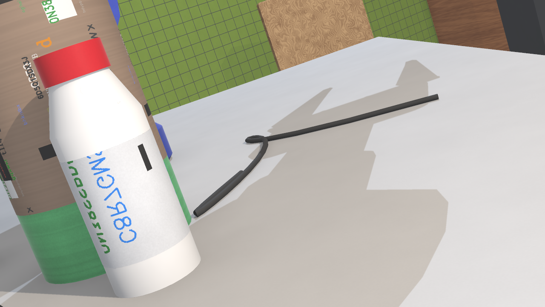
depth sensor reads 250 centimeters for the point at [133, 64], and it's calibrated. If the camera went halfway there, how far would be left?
Going by the figure you gave, it's 125 centimeters.
